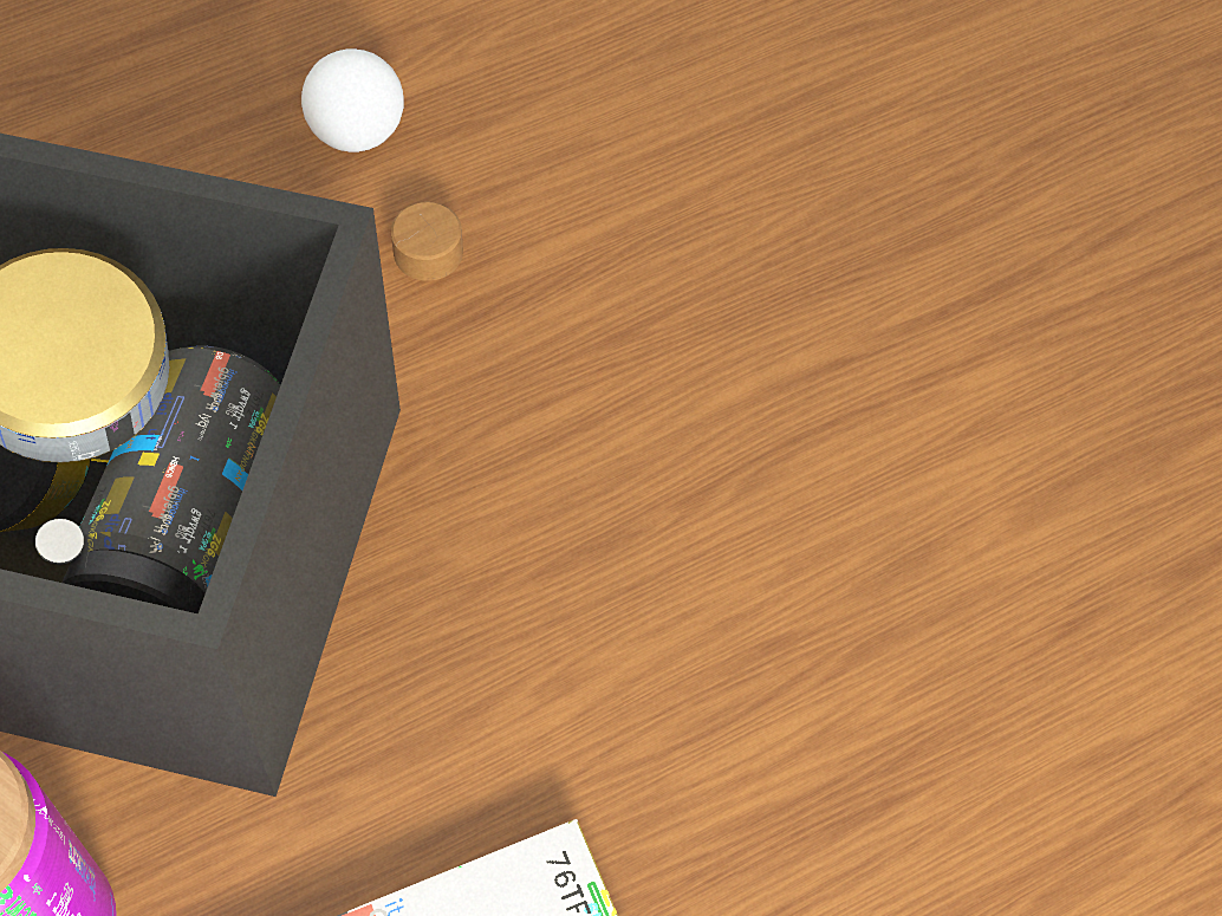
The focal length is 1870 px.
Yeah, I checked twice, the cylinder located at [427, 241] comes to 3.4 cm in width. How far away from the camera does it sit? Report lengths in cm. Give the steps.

Actual size ≈ 3.4 cm (as stated)
Edges: (392, 241), (461, 241)
Size in pixels = 461 - 392 = 69 px
Depth = focal length × actual size / size in pixels = 1870 × 3.4 / 69 = 92.1 cm
